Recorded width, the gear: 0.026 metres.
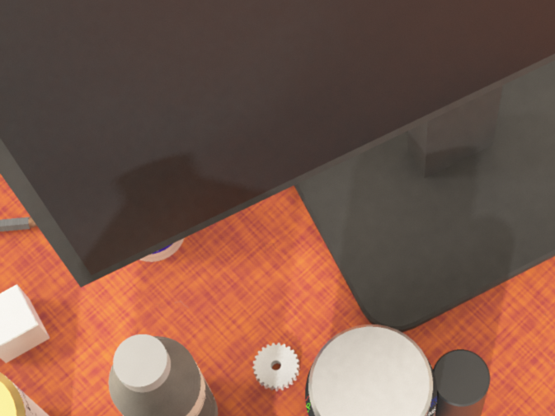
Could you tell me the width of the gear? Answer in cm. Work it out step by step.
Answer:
Actual span = 2.6 cm (from the question)
So the width is 2.6 cm.
